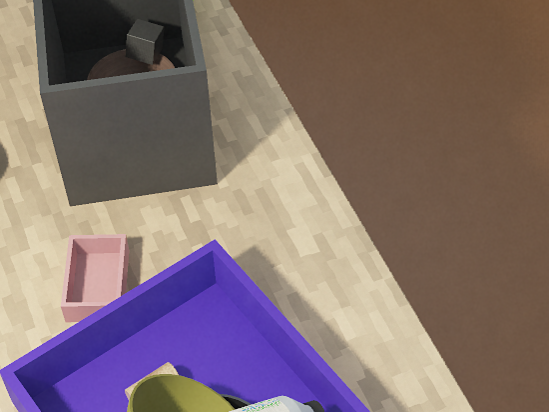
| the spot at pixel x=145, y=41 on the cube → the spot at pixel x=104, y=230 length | 0.29 metres |
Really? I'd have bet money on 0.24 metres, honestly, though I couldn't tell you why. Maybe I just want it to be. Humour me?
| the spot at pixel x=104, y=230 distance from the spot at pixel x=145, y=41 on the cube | 0.29 metres |
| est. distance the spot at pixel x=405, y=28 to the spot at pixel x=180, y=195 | 1.38 metres |
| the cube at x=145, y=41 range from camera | 1.64 metres |
